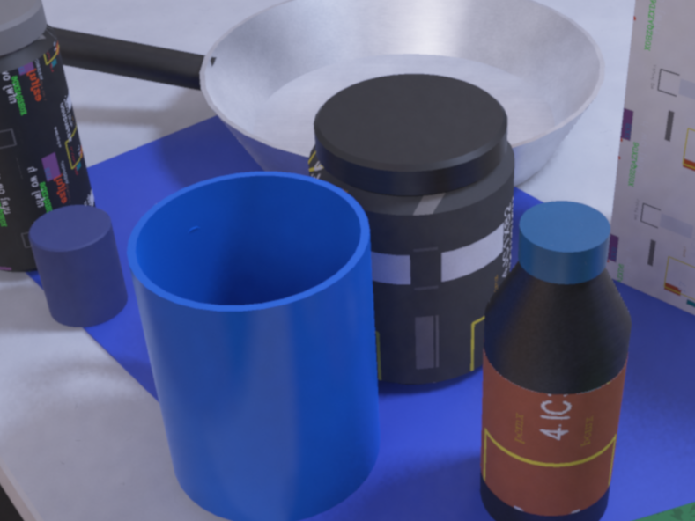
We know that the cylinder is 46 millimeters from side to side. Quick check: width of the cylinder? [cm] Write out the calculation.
True size = 4.6 cm, as given
There's nothing to calculate: the width is 4.6 cm.
